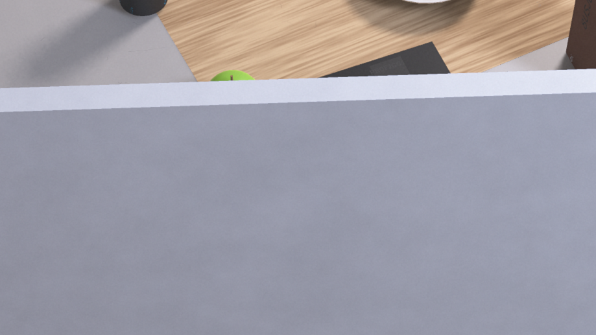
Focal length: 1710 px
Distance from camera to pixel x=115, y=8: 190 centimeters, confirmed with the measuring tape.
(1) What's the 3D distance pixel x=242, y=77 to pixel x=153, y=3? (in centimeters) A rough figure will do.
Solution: 17
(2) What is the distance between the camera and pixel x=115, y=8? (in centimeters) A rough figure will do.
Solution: 190
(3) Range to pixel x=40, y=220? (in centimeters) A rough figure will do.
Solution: 126
